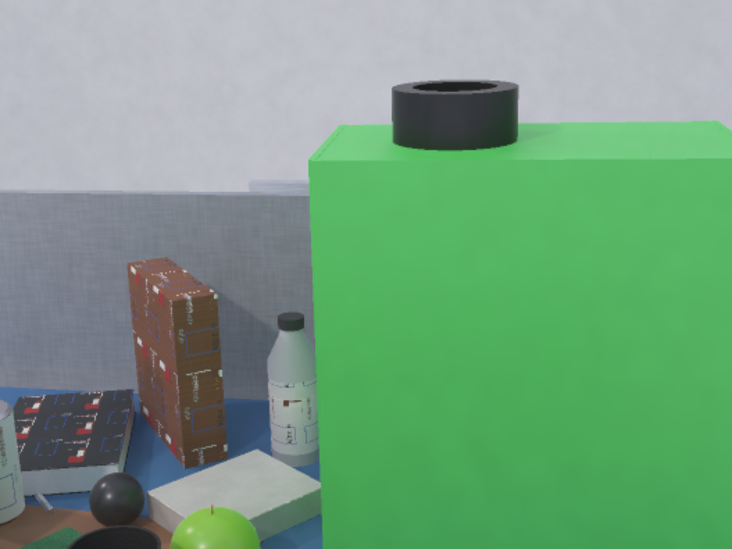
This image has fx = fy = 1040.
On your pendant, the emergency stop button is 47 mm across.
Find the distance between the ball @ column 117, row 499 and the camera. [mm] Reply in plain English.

Somewhere near 1050 mm.

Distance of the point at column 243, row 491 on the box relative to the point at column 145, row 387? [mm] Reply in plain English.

I'd say 286 mm.

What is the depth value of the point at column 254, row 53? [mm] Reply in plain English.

About 4175 mm from the camera.

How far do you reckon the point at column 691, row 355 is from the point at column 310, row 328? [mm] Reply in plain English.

I get 637 mm.

